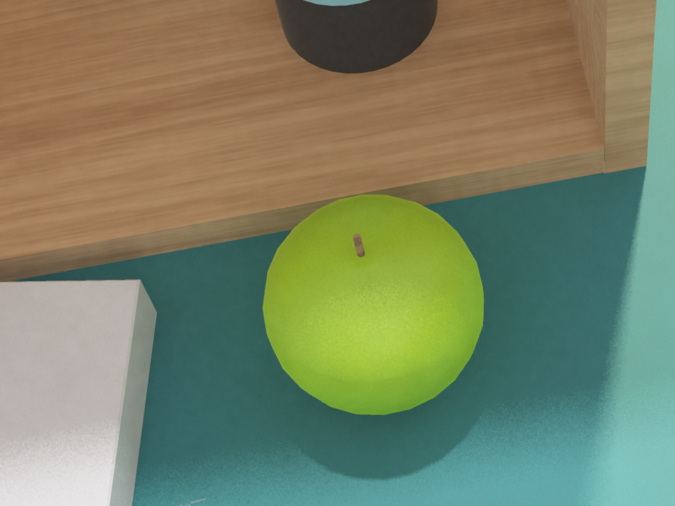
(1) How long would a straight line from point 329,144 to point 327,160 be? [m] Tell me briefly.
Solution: roughly 0.007 m
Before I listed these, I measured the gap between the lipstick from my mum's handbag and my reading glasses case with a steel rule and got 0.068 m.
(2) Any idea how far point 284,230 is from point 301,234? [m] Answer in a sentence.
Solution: That's roughly 0.073 m.
